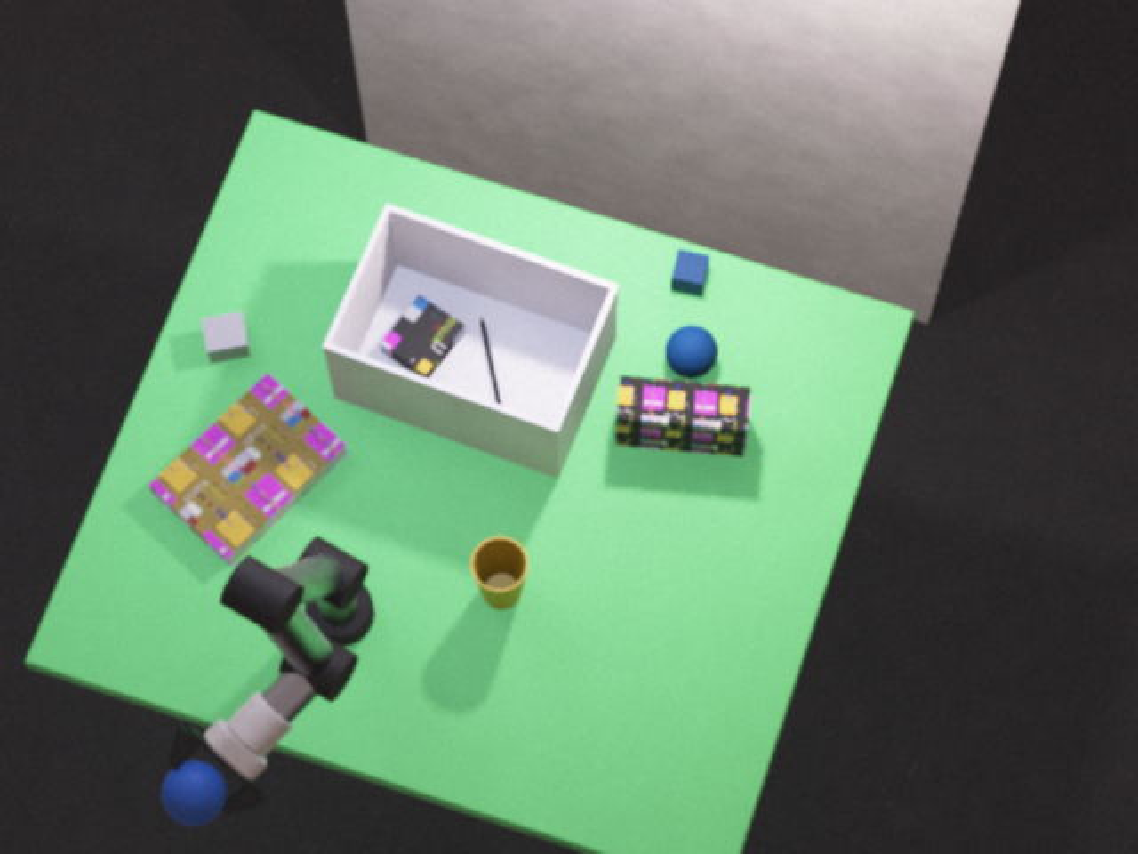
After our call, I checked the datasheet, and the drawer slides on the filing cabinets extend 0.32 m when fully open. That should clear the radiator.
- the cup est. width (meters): 0.06
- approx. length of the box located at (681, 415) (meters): 0.16
